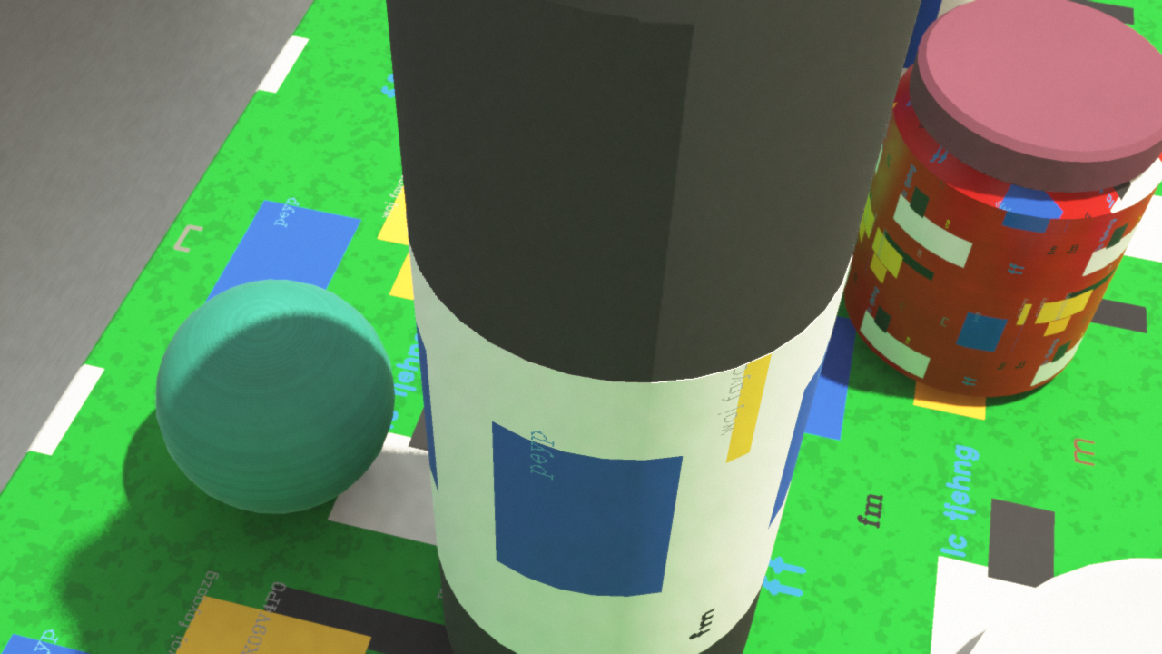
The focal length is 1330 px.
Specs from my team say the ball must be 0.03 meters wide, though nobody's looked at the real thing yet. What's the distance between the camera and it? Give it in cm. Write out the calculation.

Actual size ≈ 6.4 cm
Opposite edges: (156, 396), (395, 396)
Size in pixels = 395 - 156 = 239 px
Distance from the camera = focal length · actual size / size in pixels = 1330 · 6.4 / 239 = 35.6 cm
